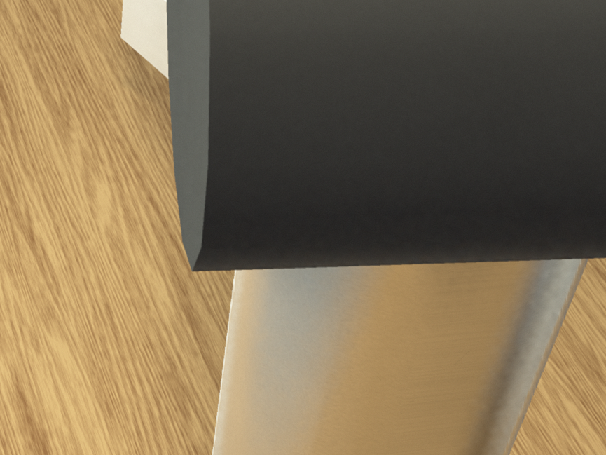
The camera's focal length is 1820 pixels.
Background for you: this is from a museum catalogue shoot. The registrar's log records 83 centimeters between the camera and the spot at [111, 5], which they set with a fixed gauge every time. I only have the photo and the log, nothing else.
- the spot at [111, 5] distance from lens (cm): 83
